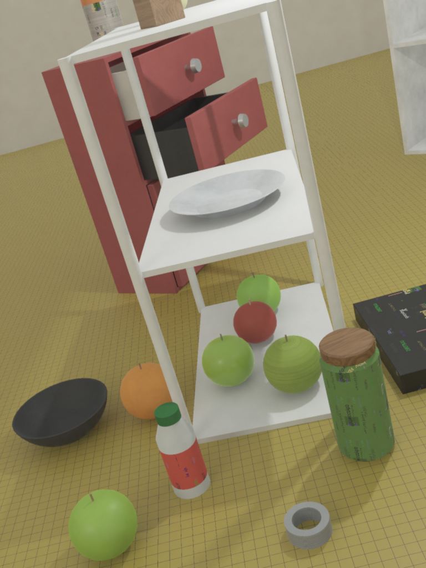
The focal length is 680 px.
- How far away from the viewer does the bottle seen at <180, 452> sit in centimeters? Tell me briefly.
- Estimated at 79.9 cm.
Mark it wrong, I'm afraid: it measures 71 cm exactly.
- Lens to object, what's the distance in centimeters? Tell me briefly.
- 71 cm from the camera.
